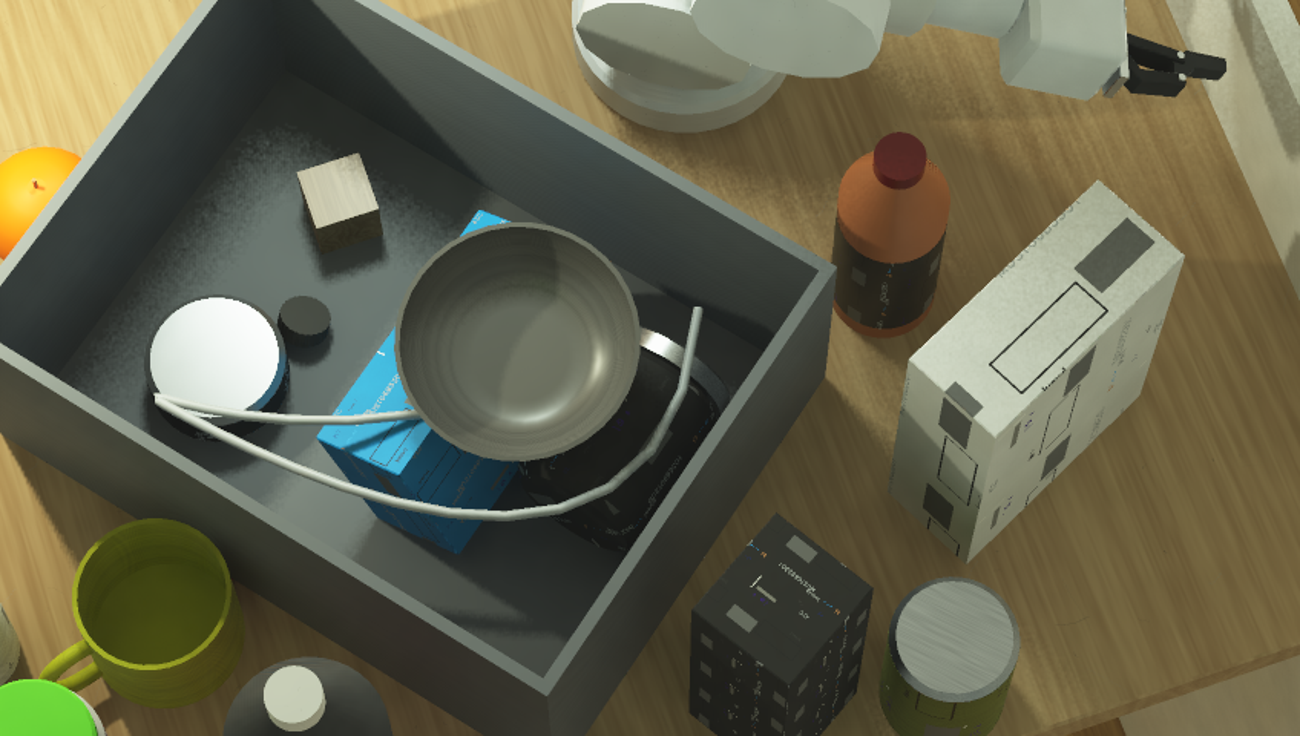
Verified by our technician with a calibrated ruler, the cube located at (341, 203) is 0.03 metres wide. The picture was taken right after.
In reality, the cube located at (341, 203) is 0.03 metres wide.
